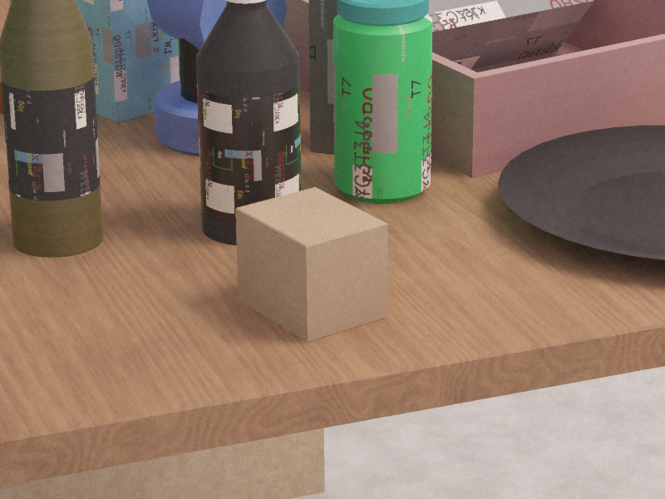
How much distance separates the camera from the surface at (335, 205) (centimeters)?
127.2
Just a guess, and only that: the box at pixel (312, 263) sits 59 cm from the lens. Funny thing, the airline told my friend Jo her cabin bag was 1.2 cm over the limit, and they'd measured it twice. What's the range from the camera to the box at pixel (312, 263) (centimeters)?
122
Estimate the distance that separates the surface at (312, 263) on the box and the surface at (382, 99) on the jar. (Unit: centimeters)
22.2
